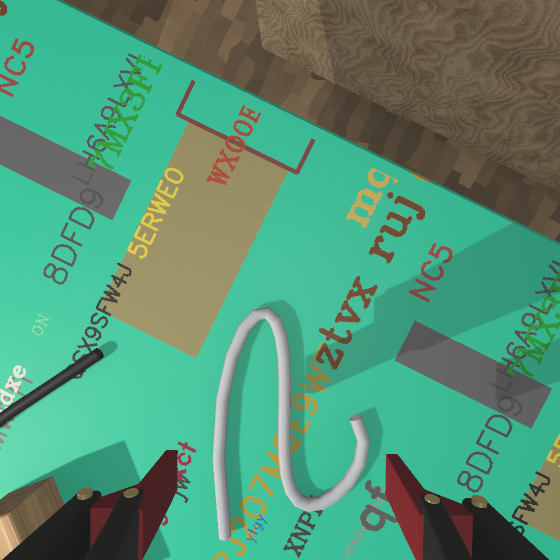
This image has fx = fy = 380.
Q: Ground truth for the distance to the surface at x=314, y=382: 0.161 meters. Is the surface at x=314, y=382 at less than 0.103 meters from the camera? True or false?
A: False.
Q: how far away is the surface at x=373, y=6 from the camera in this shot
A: 0.478 meters.
